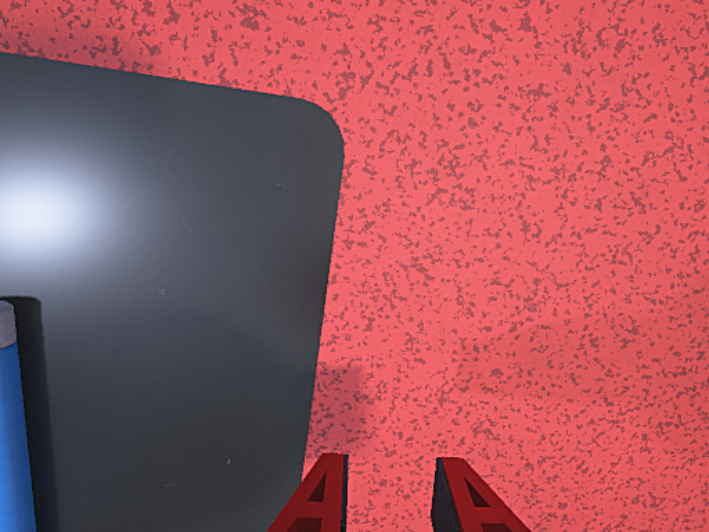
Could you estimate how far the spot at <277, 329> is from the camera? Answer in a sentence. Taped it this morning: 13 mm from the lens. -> About 13 centimeters, going by the photo. Is 13 mm a typo?
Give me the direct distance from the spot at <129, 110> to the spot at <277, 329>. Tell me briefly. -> Just about 8 centimeters.
